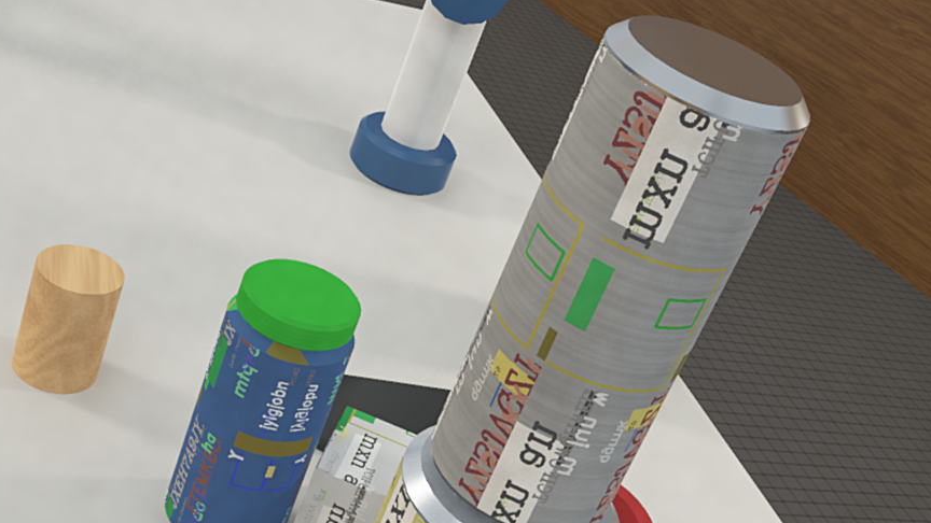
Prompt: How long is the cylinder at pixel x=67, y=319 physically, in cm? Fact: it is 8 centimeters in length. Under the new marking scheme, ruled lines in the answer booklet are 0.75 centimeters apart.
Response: 8 centimeters.

